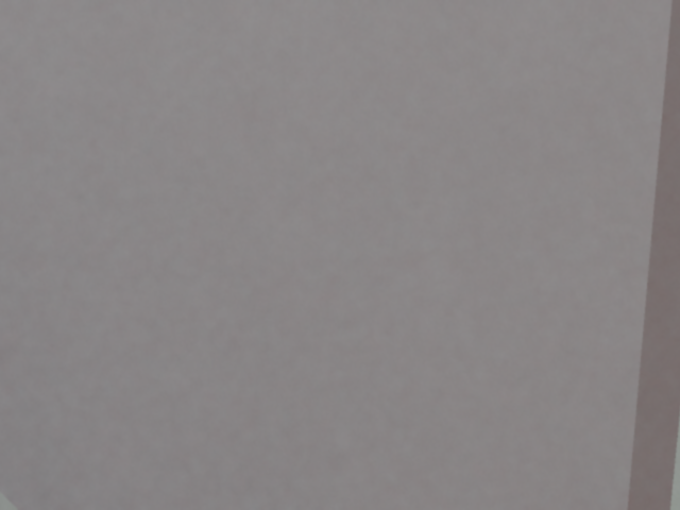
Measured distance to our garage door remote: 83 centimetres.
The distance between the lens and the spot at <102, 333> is 45.6 centimetres.
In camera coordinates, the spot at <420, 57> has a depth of 34.2 centimetres.
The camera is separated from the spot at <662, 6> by 29.8 centimetres.
